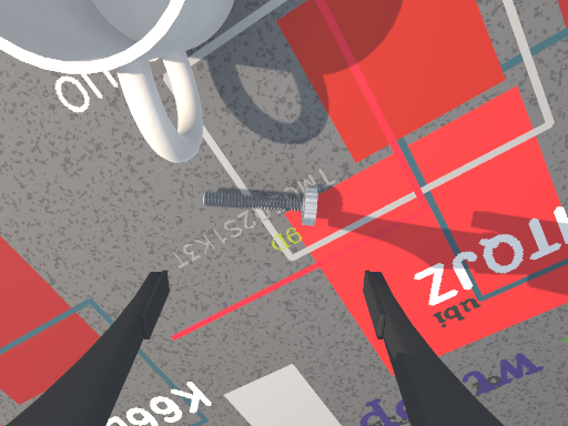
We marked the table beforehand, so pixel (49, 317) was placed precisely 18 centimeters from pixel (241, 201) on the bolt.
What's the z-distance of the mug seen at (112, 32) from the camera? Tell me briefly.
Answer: In camera coordinates, the mug seen at (112, 32) has a depth of 21.1 centimeters.
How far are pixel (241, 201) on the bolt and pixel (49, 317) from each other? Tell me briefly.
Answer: The straight-line distance between pixel (241, 201) on the bolt and pixel (49, 317) is 18 centimeters.
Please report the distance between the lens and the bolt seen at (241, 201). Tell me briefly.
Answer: The camera sees the bolt seen at (241, 201) at a depth of 24.9 centimeters.
